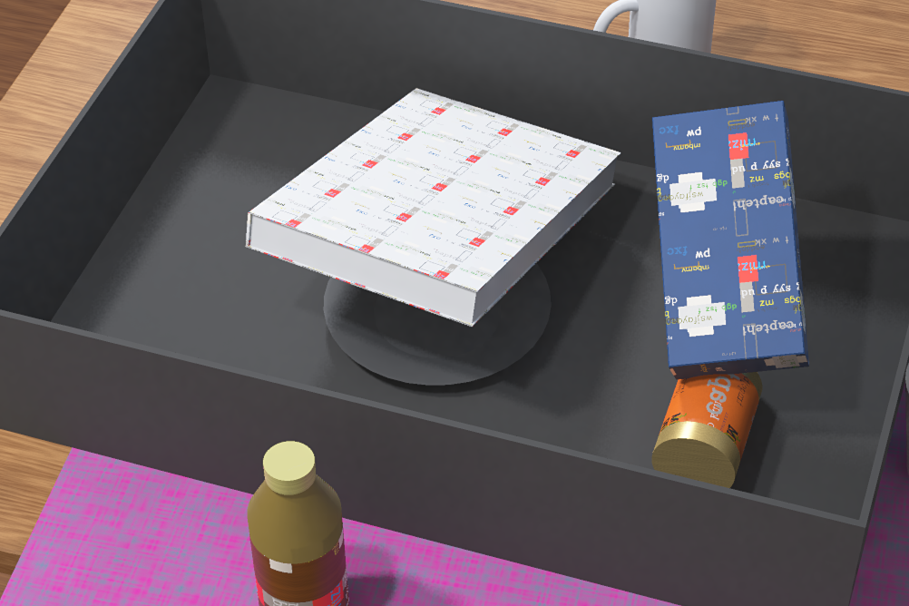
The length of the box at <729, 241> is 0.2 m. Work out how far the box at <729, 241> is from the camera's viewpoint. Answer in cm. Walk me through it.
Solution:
Real size = 20.0 cm (as stated)
Endpoints: (717, 109), (739, 373)
Apparent size = sqrt((739 - 717)^2 + (373 - 109)^2) = 265 px
Focal length ≈ 2050 px
Depth = focal length * real size / apparent size = 2050 * 20.0 / 265 = 154.7 cm
